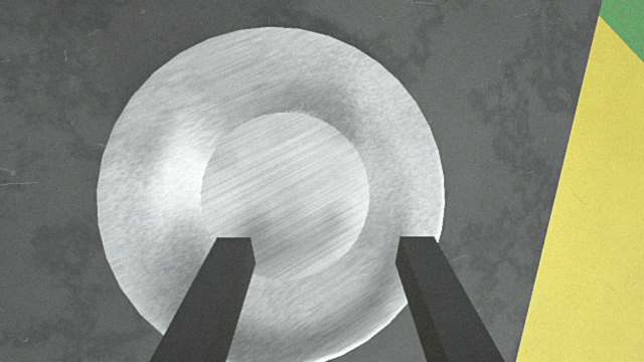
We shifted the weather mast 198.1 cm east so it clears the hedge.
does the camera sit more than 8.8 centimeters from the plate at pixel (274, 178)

Yes.

